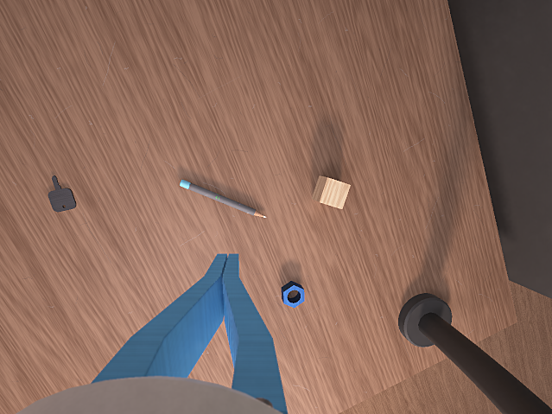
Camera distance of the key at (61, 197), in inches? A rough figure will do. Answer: 15 inches
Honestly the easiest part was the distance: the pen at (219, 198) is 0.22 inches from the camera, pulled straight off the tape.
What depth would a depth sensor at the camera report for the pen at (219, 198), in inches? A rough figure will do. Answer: Roughly 17 inches. The 0.22 inches figure must have the wrong number or unit.
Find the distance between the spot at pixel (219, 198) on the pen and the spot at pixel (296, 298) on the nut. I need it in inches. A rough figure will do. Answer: 8 inches
